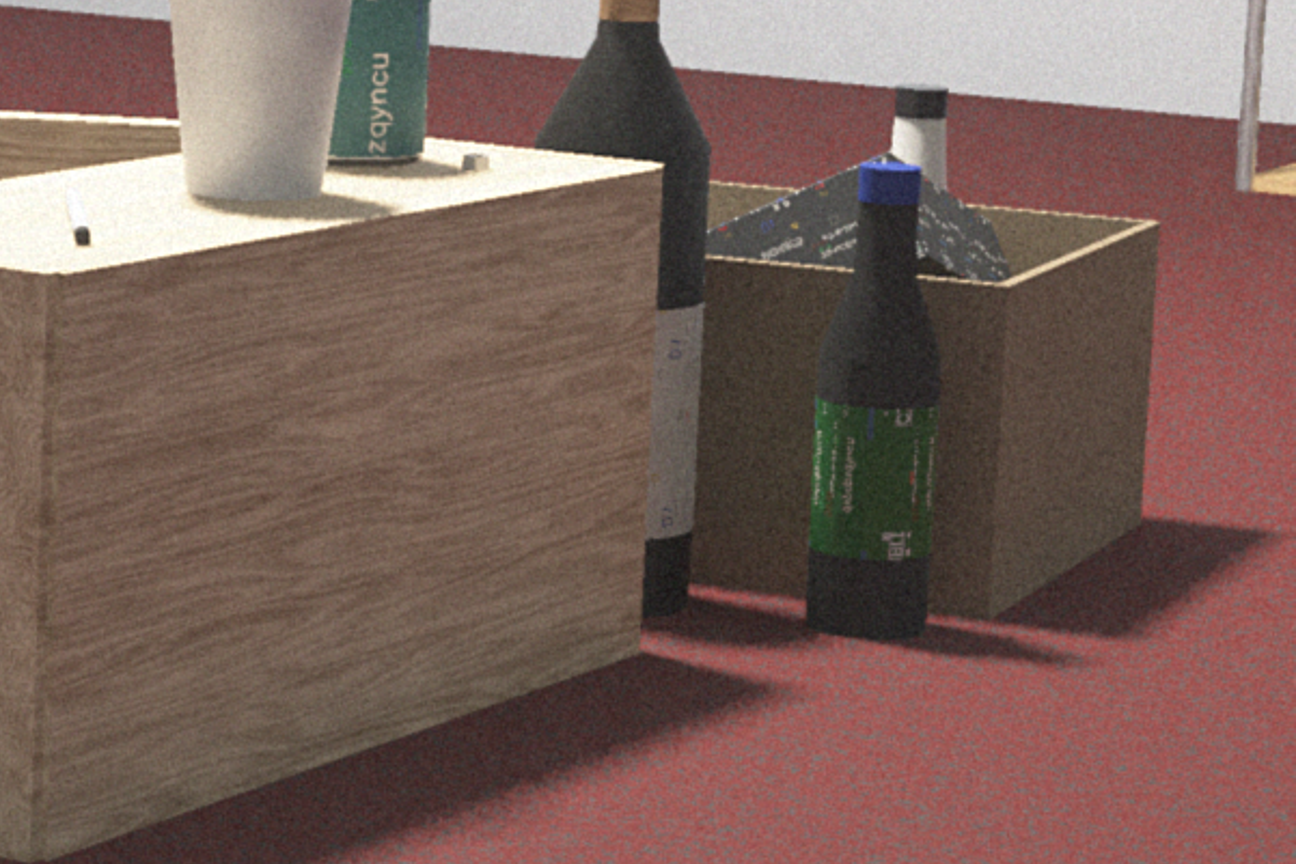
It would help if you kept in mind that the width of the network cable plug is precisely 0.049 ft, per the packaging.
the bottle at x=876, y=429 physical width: 0.2 ft
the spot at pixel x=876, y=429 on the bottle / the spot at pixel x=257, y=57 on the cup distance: 1.4 ft
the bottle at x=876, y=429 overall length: 0.8 ft
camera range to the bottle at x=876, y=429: 7.8 ft
